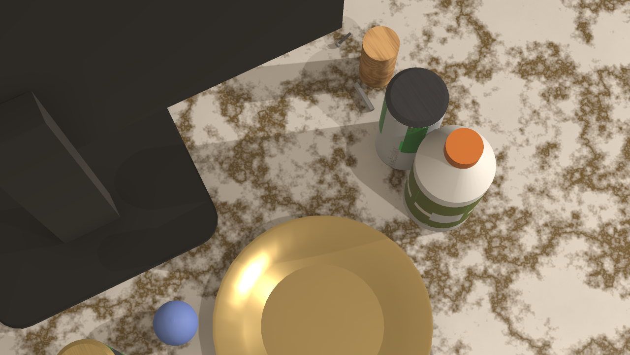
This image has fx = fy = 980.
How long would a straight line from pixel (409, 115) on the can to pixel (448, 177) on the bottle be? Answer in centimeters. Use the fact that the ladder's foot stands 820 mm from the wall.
6 cm

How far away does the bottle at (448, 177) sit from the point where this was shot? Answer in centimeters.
79.3 cm

